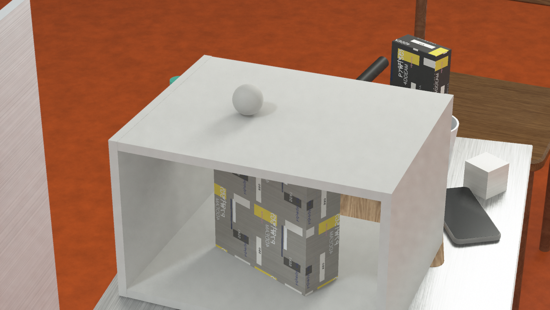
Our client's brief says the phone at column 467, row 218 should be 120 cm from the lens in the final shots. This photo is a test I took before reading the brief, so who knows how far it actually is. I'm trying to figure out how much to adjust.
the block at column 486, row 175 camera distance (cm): 181
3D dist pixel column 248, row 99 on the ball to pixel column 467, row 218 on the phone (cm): 42
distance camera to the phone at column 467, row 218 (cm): 176
